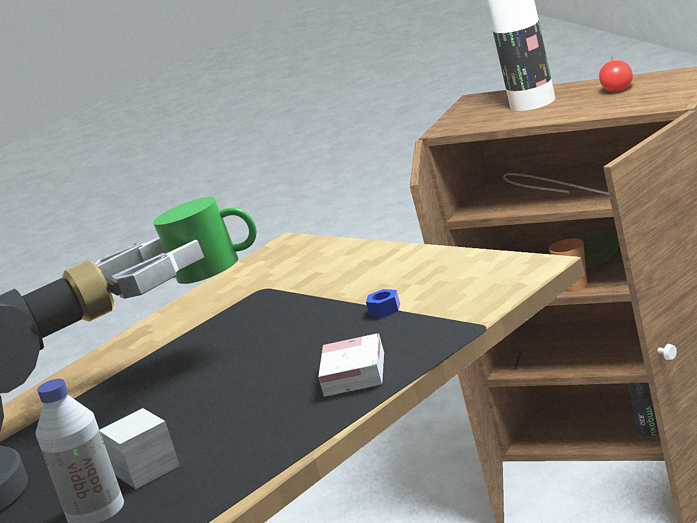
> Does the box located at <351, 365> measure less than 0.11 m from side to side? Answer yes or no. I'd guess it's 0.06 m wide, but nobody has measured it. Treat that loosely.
Yes.
